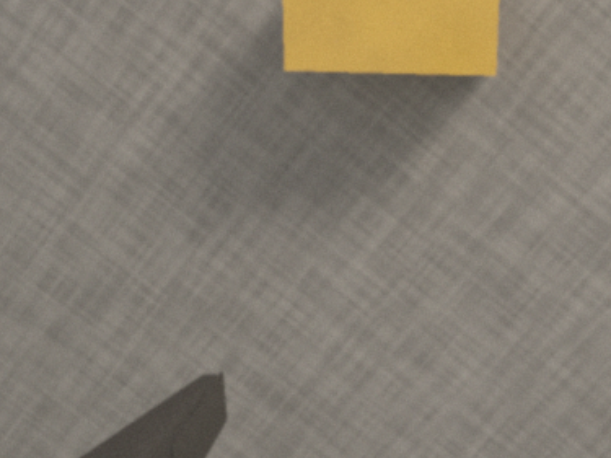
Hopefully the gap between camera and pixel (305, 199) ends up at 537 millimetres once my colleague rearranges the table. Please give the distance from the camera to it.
295 millimetres.

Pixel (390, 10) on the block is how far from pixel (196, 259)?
154 millimetres.

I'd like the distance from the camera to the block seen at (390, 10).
216 millimetres.

